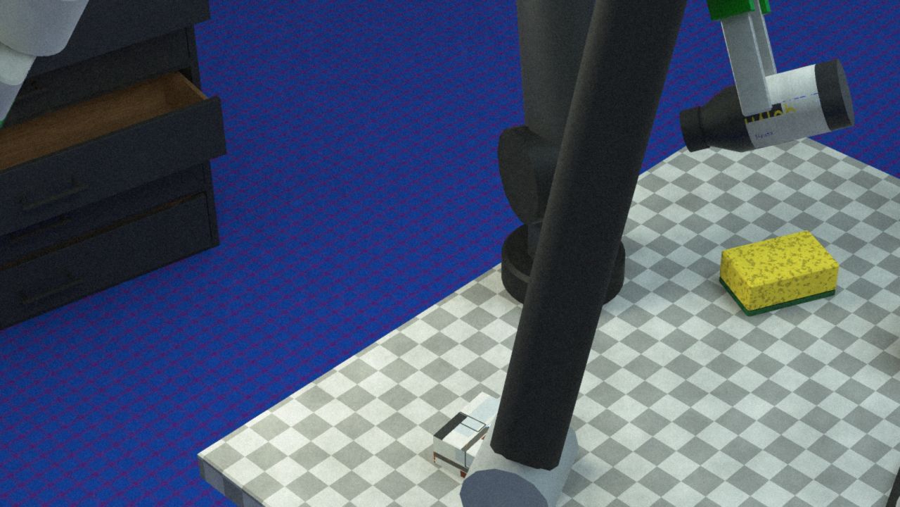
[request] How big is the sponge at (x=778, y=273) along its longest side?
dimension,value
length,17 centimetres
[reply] 17 centimetres.
